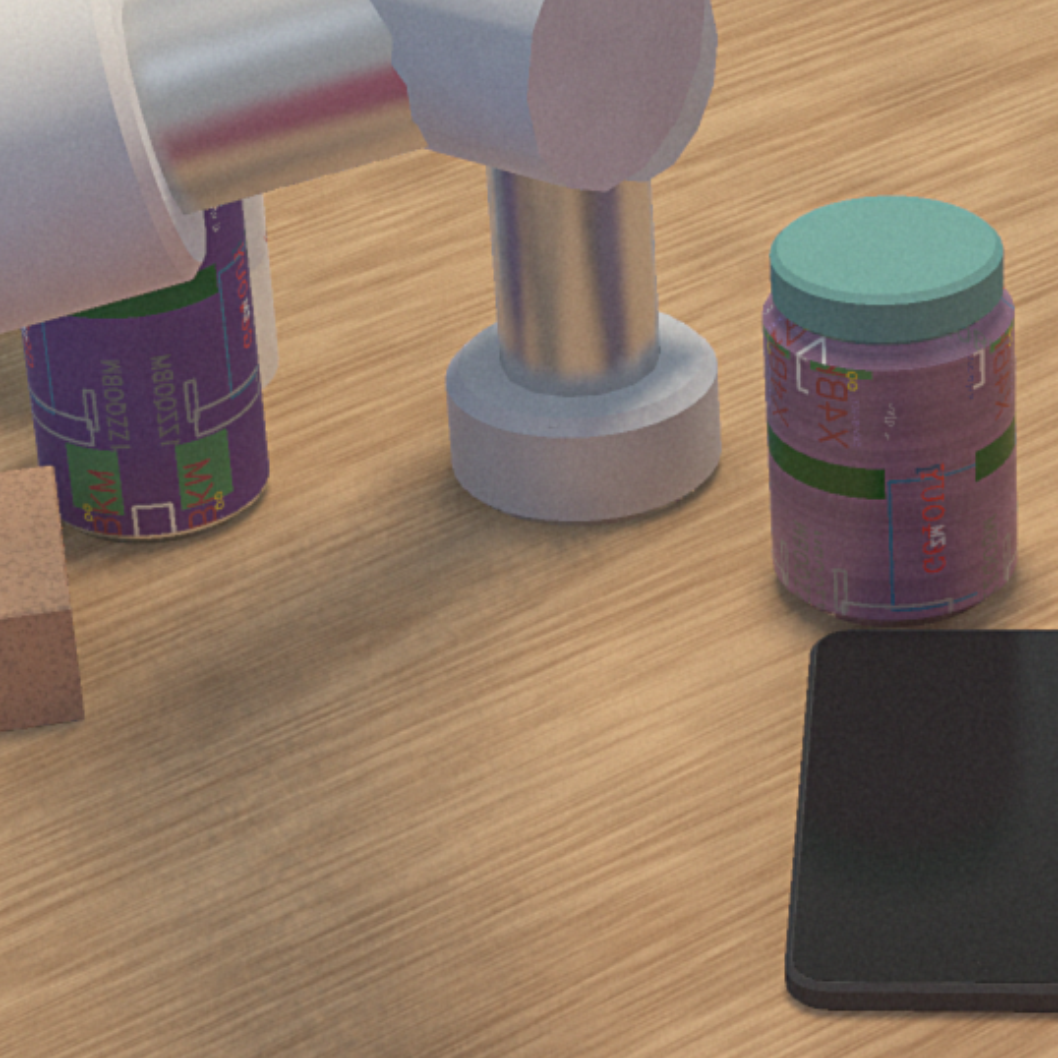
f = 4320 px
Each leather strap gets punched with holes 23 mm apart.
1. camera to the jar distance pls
1132 mm.
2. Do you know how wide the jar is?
66 mm.
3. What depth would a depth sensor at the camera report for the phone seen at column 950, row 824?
1069 mm.
